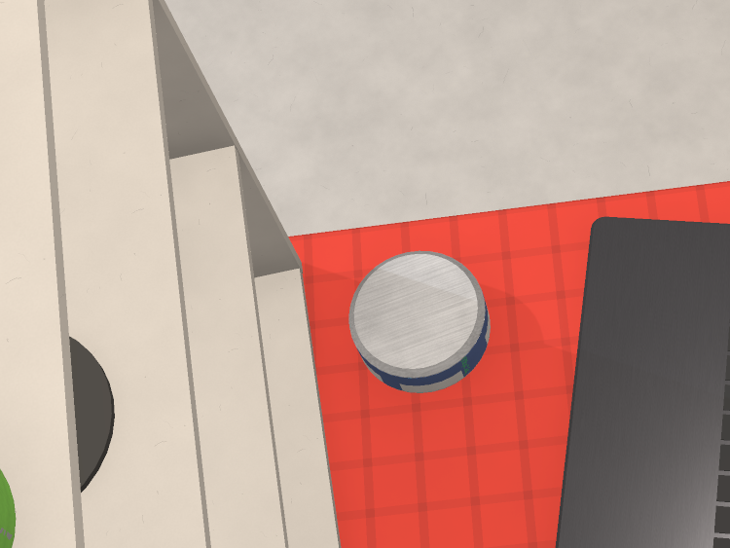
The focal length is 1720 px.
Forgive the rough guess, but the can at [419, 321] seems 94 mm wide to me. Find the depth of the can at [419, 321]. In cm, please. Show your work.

True size ≈ 8.3 cm
Endpoints: (359, 352), (480, 291)
Size in pixels = √((480 - 359)² + (352 - 291)²) = 136 px
Depth = focal length × true size / size in pixels = 1720 × 8.3 / 136 = 105.0 cm
